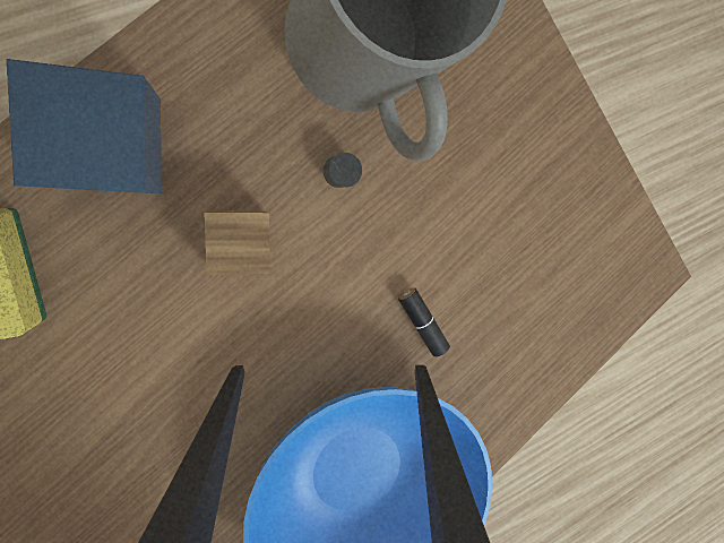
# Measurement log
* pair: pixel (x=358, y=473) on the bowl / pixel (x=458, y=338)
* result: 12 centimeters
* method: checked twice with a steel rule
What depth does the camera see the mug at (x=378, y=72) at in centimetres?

19.7 cm.

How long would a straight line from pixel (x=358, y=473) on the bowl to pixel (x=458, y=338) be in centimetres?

12 cm.

